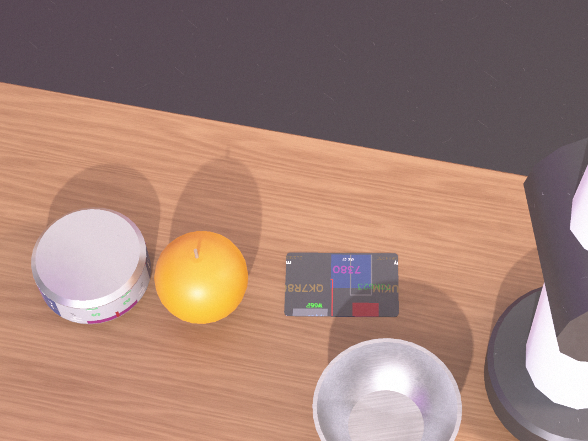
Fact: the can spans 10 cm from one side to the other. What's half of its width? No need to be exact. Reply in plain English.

It works out to 5 cm.

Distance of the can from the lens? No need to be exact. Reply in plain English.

The depth is 113 cm.

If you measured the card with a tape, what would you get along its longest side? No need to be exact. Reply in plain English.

It's 10 cm long.

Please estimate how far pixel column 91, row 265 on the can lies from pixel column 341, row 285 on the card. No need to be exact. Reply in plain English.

22 cm

